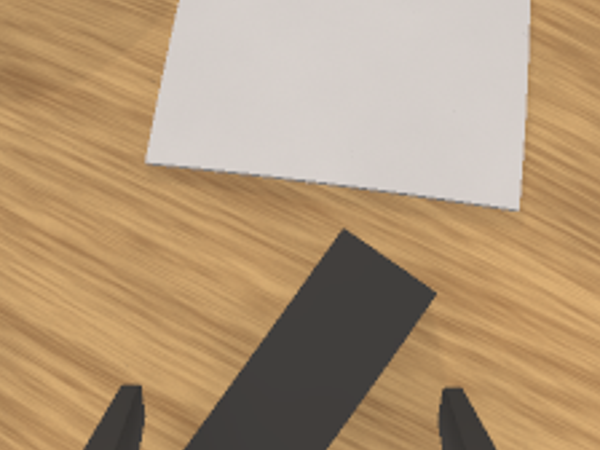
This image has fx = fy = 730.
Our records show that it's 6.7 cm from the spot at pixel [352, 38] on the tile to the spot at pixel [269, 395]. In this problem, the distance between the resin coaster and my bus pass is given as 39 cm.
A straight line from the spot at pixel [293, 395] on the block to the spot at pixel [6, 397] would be 5.5 cm long.
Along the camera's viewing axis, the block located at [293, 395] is 11.3 cm out.
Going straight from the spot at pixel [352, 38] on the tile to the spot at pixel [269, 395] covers 6.7 cm.
